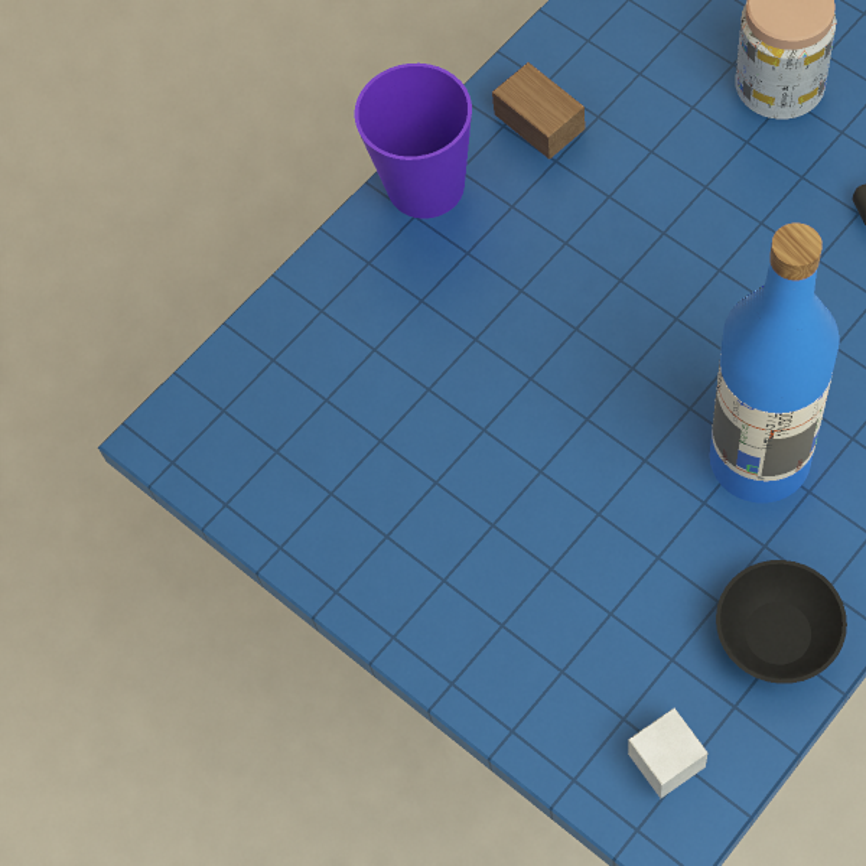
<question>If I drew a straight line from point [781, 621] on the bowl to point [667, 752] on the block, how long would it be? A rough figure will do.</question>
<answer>14 cm</answer>
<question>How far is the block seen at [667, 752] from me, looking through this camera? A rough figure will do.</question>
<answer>120 cm</answer>
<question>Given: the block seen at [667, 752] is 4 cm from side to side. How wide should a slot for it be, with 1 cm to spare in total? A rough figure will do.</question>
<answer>5 cm</answer>
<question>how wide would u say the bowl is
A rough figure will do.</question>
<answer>8 cm</answer>
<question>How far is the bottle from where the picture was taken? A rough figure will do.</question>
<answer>105 cm</answer>
